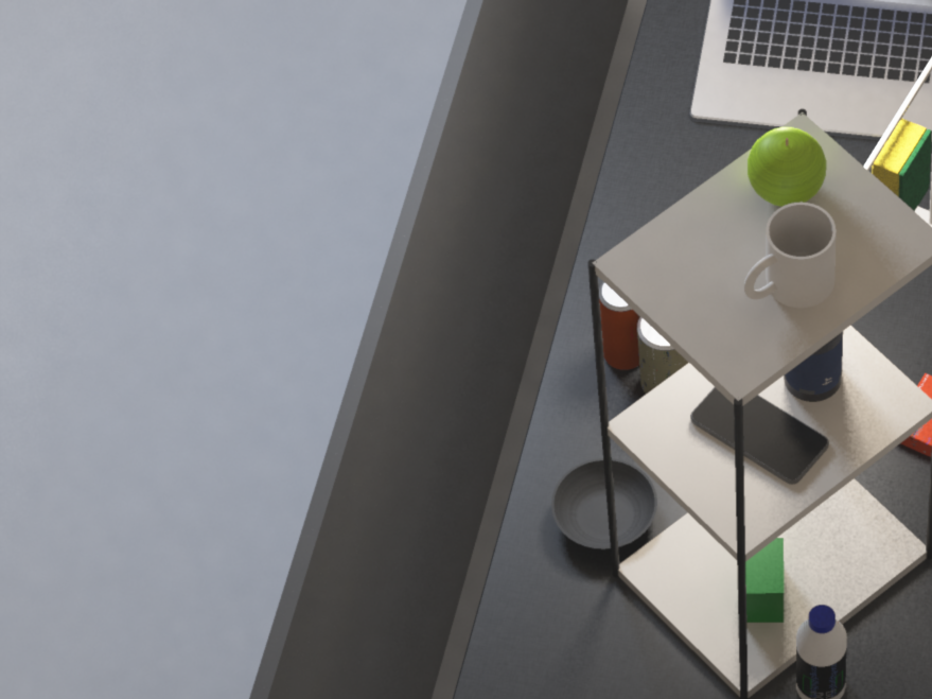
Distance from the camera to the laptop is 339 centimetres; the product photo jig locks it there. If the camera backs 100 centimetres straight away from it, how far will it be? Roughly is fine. 439 centimetres
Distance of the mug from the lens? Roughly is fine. approx. 264 centimetres
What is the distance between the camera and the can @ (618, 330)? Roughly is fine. approx. 317 centimetres
